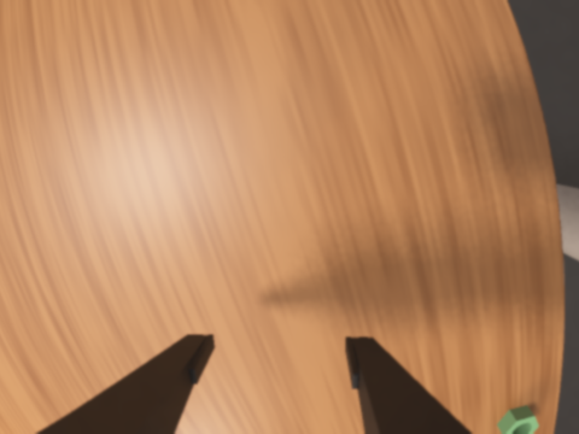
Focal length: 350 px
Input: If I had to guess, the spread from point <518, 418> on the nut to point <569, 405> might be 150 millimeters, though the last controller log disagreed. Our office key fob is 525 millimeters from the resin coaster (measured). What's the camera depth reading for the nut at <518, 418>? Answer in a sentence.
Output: The nut at <518, 418> has a depth from the camera of 128 millimeters.
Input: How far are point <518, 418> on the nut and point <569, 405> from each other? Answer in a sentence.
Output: As the crow flies, point <518, 418> on the nut to point <569, 405> is 1276 millimeters.
